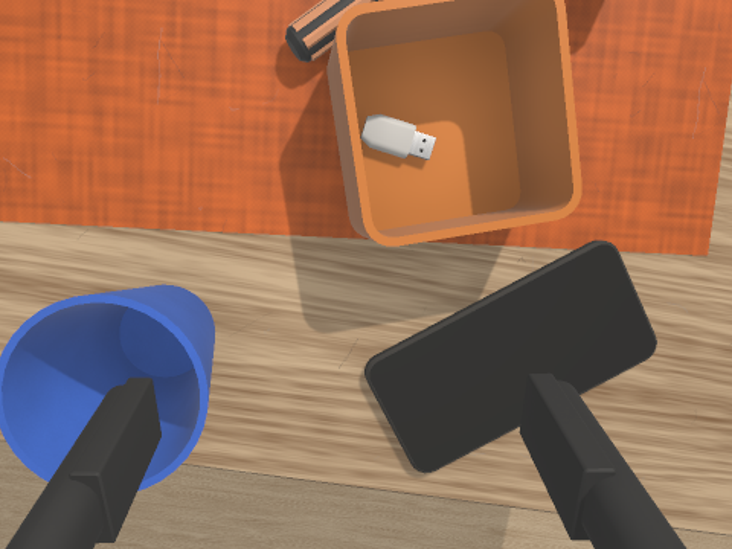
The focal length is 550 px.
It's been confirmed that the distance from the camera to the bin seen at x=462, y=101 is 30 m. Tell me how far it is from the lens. Roughly 29.8 cm. The 30 m figure must have the wrong number or unit.
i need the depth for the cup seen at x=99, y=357 Maybe 26.6 cm.
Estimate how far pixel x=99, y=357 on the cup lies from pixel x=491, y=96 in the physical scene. That's roughly 24.6 cm.
